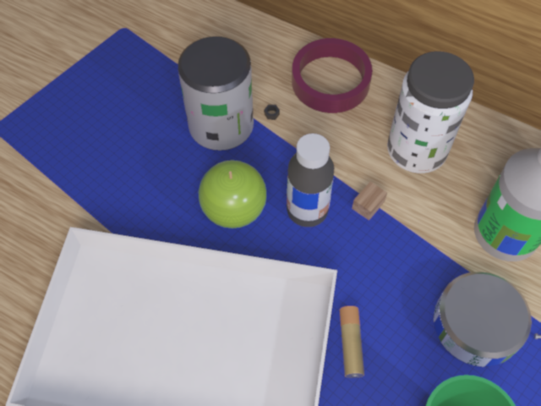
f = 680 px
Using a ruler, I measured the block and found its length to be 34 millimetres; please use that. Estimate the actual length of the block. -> 34 millimetres
